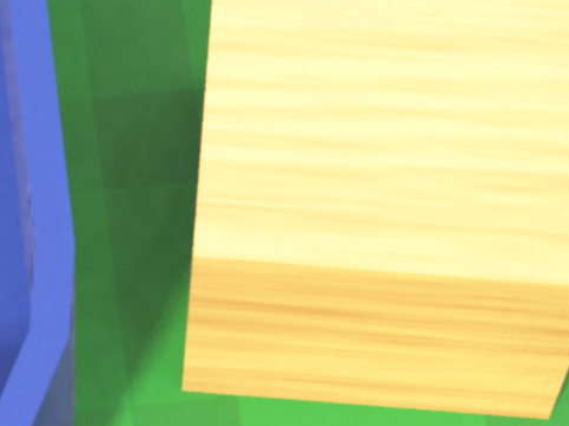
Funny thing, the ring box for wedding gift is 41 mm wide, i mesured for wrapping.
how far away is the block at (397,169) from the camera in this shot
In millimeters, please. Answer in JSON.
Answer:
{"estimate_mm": 343}
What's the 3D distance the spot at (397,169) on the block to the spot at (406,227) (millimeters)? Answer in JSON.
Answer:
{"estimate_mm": 8}
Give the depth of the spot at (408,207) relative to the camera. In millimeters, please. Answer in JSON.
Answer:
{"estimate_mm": 341}
